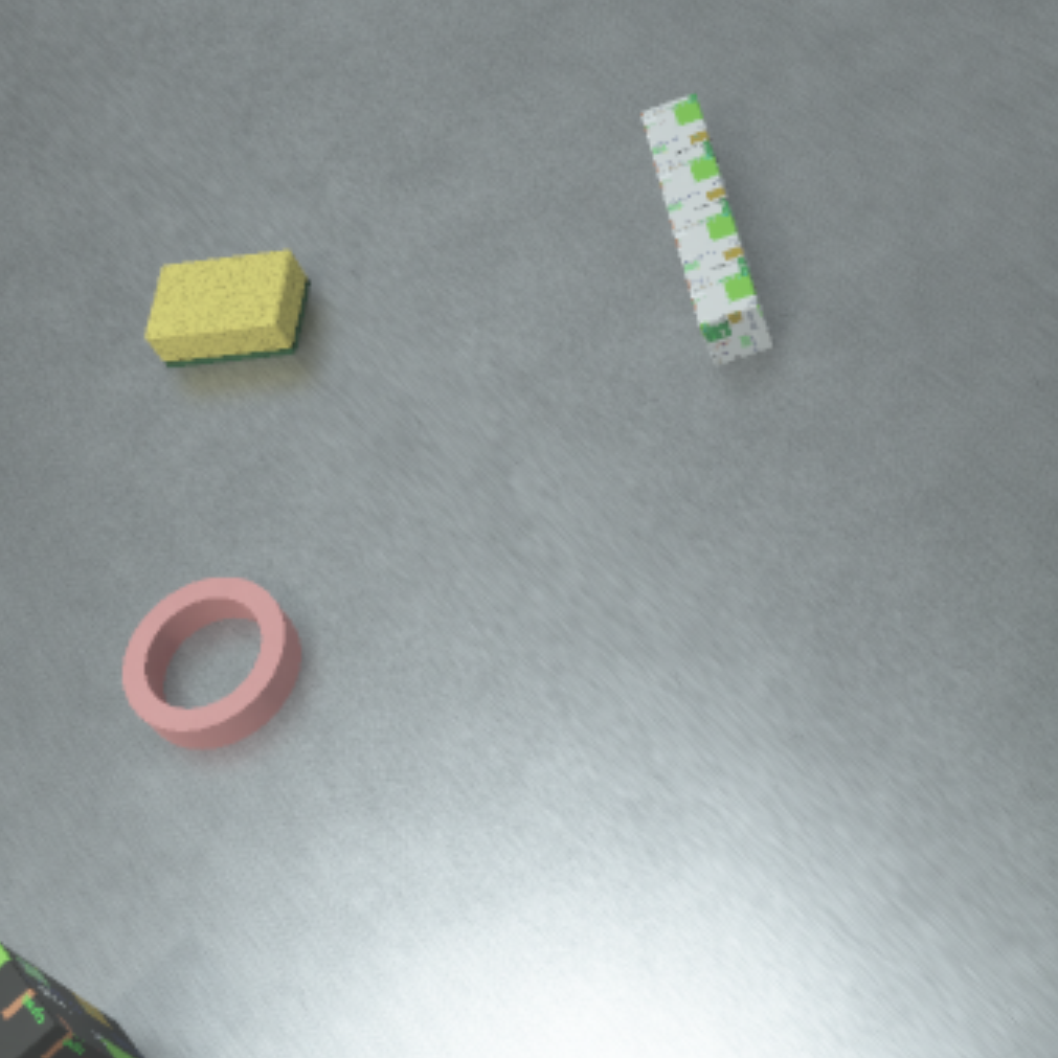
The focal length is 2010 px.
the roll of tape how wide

10.3 cm

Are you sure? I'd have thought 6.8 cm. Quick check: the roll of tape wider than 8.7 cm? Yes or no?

yes

